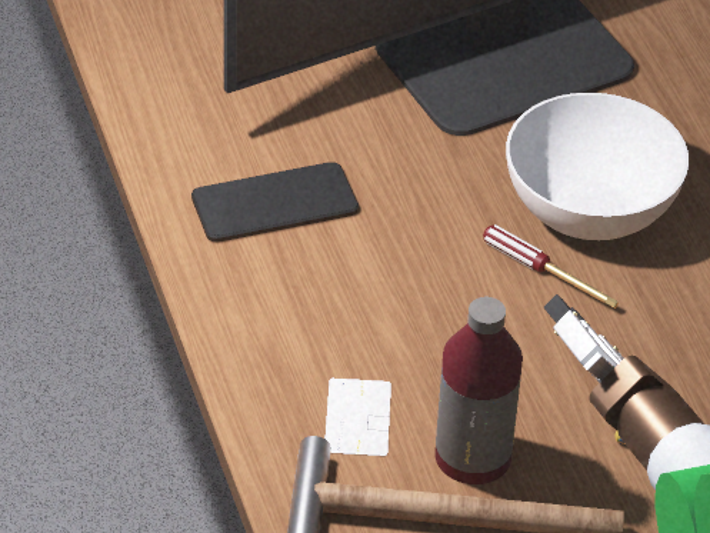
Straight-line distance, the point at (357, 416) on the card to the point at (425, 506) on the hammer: 0.4 ft.
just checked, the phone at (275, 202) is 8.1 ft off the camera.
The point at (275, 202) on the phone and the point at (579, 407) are 1.2 ft apart.
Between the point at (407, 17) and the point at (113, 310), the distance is 2.9 ft.
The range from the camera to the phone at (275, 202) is 8.1 ft.
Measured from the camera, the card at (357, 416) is 7.5 ft away.
